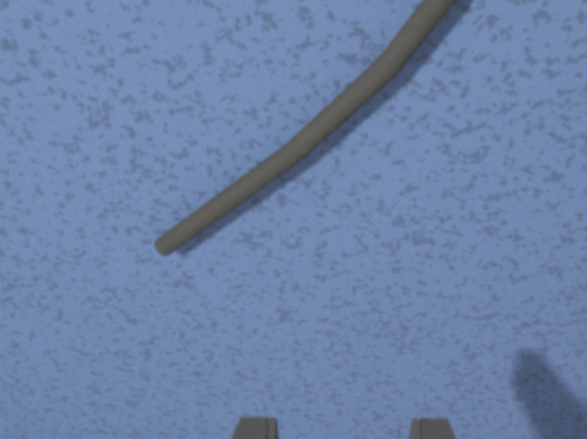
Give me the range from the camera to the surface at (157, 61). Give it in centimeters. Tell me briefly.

19.1 cm from the camera.

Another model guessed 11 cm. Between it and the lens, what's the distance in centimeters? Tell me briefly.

Looks like 19.1 cm.

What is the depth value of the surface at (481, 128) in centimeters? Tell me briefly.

Close to 19.7 cm.

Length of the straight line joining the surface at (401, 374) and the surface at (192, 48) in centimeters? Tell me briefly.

Looks like 14.9 cm.

